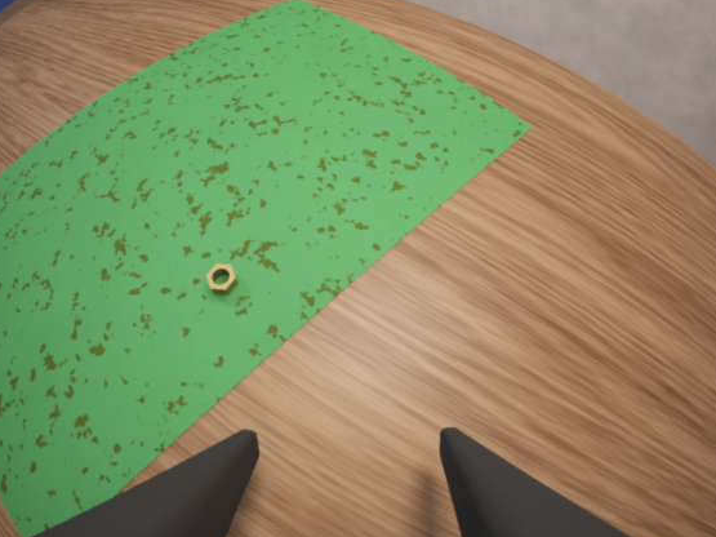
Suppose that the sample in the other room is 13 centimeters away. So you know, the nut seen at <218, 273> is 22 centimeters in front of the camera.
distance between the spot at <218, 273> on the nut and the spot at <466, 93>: 24 centimeters
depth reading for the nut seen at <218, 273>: 22 centimeters
